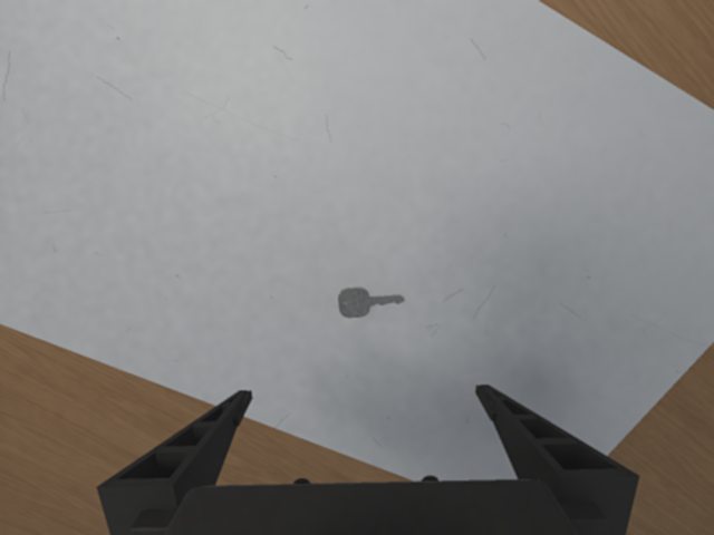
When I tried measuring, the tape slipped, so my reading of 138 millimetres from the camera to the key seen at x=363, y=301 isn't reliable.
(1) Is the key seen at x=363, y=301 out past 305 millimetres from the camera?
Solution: No
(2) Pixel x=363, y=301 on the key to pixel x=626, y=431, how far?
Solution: 273 millimetres
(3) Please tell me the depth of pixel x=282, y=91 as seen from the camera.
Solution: 215 millimetres
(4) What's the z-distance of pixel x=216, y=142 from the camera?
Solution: 224 millimetres
